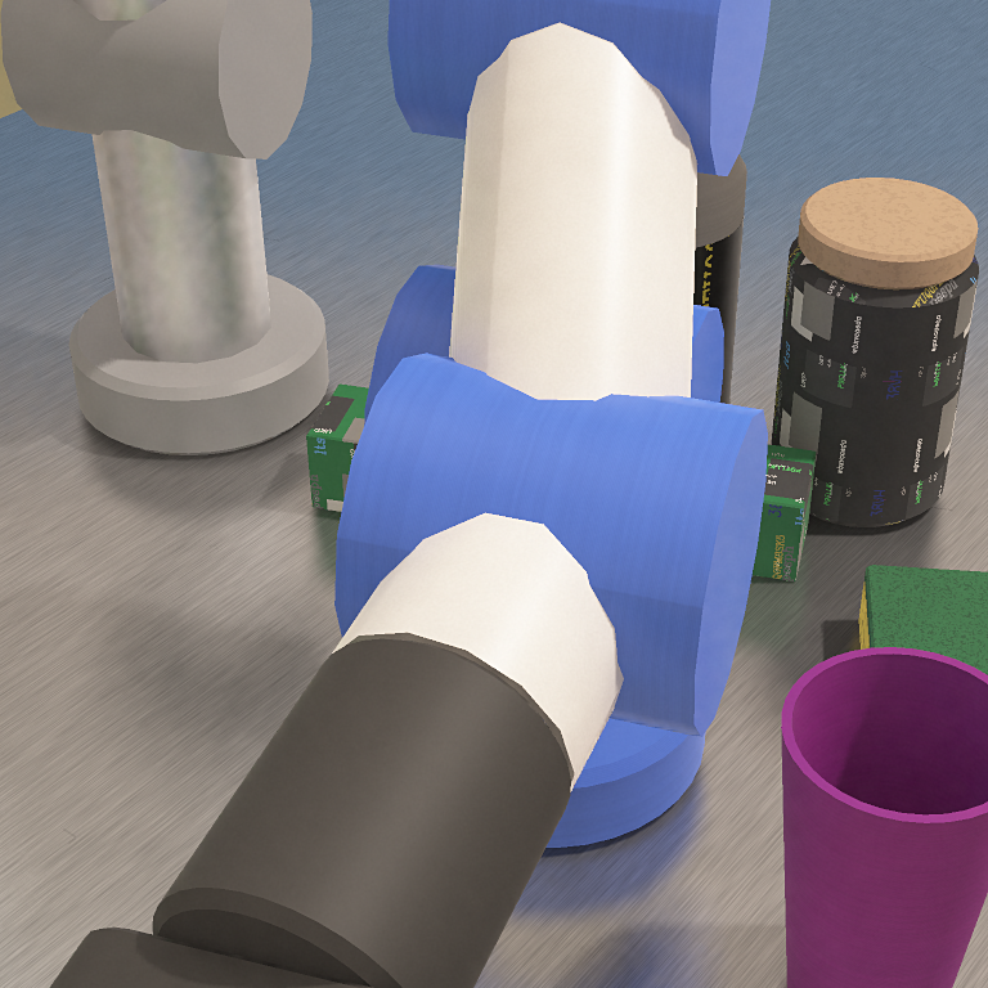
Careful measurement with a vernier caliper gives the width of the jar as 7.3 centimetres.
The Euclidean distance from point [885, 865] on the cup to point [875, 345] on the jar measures 26.9 centimetres.
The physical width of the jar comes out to 7.3 centimetres.
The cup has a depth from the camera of 49.8 centimetres.
